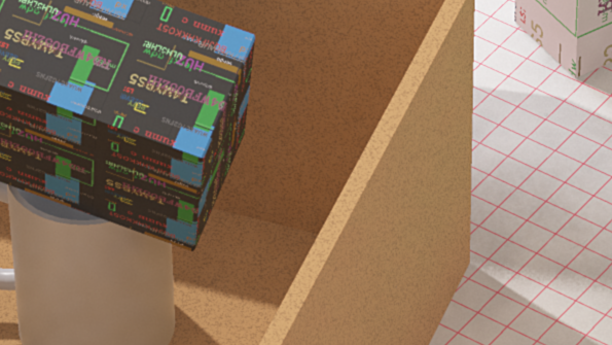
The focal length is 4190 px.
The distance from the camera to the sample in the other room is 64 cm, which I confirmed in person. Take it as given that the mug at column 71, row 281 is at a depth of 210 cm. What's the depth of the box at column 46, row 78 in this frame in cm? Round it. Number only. 199
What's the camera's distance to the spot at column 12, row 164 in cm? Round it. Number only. 206
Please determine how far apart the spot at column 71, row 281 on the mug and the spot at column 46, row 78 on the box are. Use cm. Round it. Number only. 15
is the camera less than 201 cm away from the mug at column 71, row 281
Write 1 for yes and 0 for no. 0
